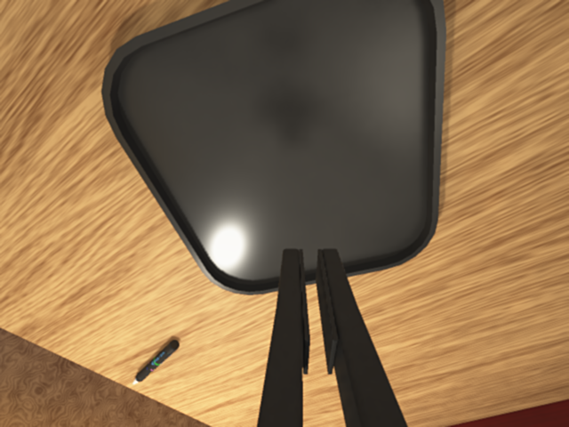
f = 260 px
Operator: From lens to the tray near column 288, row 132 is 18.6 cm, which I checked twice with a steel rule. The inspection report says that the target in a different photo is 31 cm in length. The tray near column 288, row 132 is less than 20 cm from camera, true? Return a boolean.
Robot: True
